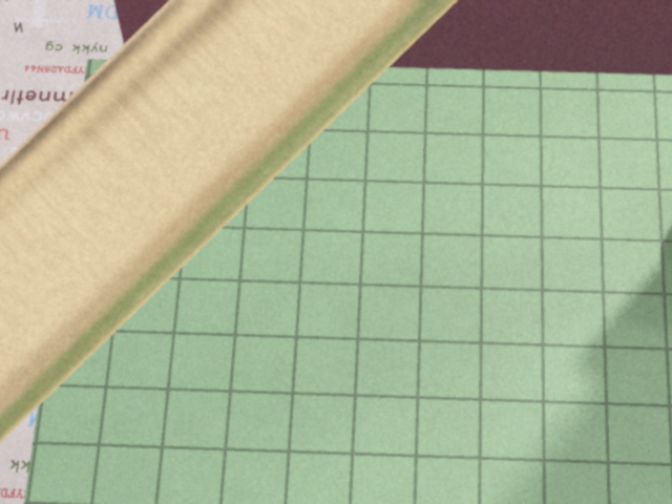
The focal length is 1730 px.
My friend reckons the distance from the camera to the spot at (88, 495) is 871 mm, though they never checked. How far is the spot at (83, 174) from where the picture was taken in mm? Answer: 352
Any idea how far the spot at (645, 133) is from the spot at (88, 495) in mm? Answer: 328
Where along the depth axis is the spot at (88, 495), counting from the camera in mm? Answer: 786
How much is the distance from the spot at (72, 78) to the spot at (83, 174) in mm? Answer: 1435
